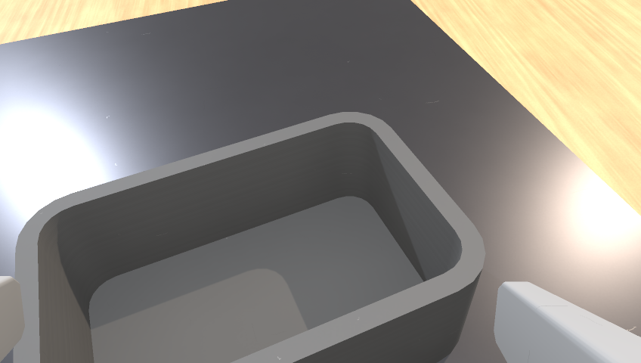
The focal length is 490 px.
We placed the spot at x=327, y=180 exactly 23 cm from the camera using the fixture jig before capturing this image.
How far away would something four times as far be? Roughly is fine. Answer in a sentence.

Going by the figure you gave, it's 92 cm.

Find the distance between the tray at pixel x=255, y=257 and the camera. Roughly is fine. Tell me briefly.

Depth: 22 cm.

